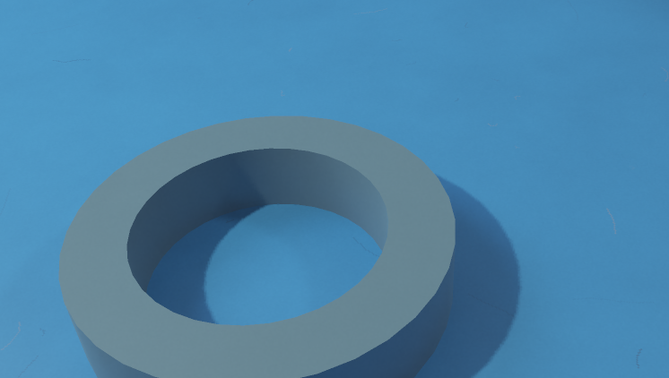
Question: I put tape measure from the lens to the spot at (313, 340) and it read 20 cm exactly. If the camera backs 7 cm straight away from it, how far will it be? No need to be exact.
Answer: It works out to 27 cm.

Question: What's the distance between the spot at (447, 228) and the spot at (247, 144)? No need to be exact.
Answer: 8 cm

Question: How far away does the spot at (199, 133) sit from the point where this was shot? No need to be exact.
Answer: 28 cm.

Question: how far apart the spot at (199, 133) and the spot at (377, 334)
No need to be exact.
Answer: I get 11 cm.

